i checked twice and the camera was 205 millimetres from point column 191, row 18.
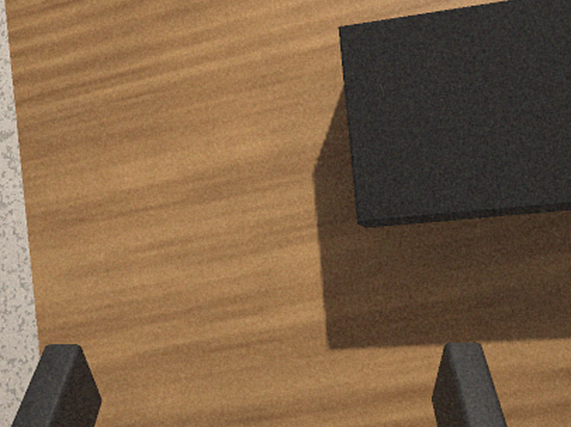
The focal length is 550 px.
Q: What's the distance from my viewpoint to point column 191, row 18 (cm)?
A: 20.5 centimeters from the camera.
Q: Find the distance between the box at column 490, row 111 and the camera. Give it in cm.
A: That's 14.5 centimeters.
